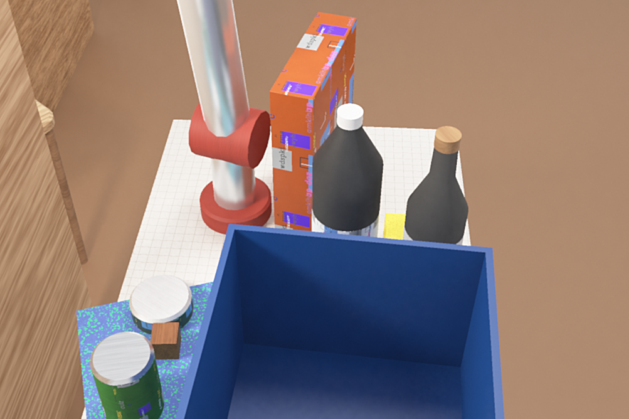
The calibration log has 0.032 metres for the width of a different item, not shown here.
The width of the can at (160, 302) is 0.083 metres.
